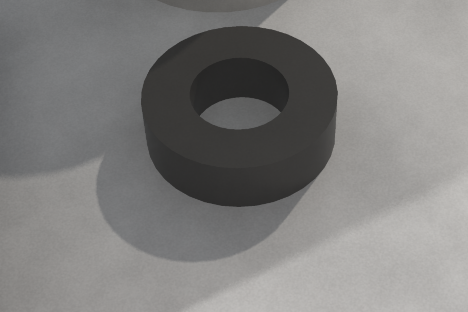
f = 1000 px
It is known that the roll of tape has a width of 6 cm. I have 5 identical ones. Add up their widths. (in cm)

30 cm.

